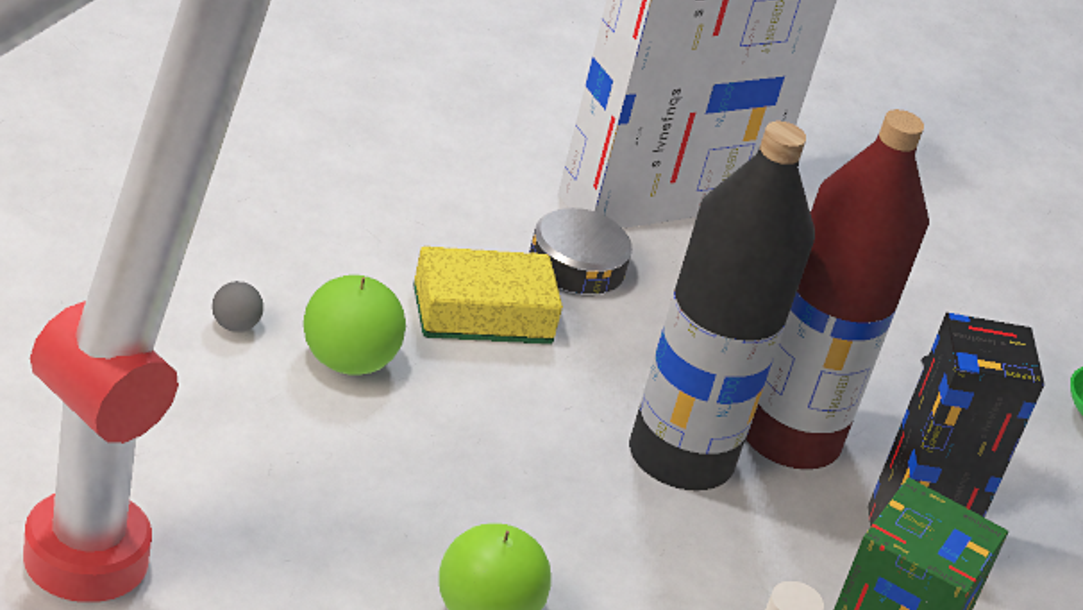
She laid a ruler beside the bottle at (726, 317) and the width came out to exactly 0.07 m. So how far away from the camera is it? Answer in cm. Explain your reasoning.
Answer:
Real size = 7.0 cm (given)
Endpoints: (676, 288), (786, 321)
Size in pixels = √((786 - 676)² + (321 - 288)²) = 115 px
Focal length ≈ 2270 px
Depth = focal length × real size / size in pixels = 2270 × 7.0 / 115 = 138.2 cm
